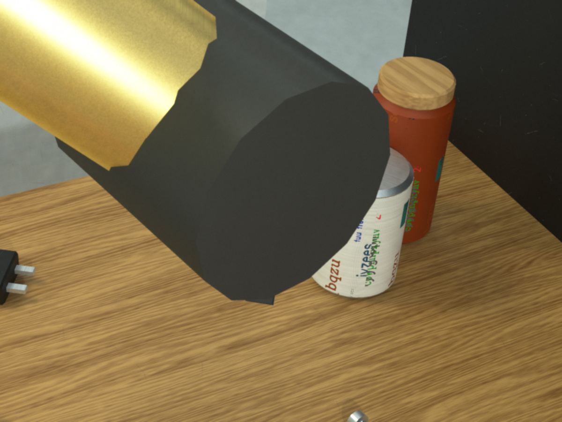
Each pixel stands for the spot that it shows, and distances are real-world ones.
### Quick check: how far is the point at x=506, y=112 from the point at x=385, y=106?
17.2 centimeters

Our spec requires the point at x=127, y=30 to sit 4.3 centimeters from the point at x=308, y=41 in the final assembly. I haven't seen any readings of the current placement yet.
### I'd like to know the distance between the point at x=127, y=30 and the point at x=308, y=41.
279.6 centimeters

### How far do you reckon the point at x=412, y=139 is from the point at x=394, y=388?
20.2 centimeters

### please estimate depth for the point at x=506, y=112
103.5 centimeters

